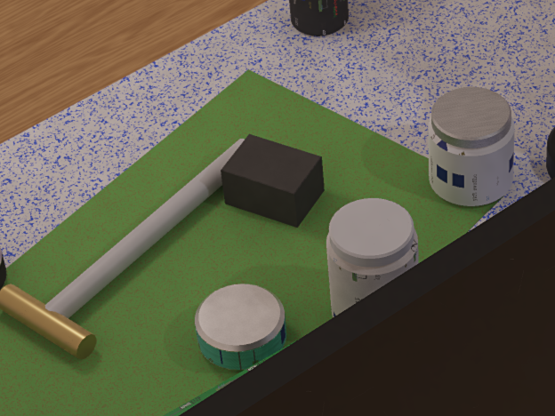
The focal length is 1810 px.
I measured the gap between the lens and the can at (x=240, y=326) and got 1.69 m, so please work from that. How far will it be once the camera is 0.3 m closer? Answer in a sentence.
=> That comes to 1.39 m.
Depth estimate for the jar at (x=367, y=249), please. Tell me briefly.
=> 1.64 m.
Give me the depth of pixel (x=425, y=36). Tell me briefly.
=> 2.03 m.
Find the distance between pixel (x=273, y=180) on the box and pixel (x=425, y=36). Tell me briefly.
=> Straight line: 0.32 m.
